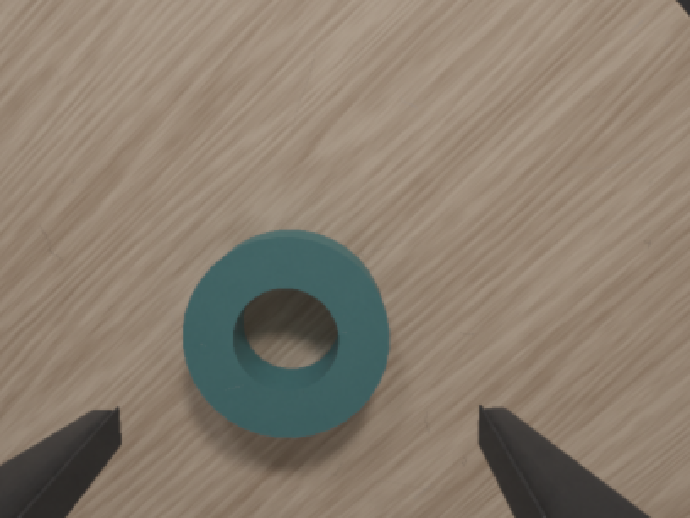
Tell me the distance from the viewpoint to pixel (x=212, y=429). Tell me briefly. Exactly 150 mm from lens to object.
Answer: The answer is 150 mm.
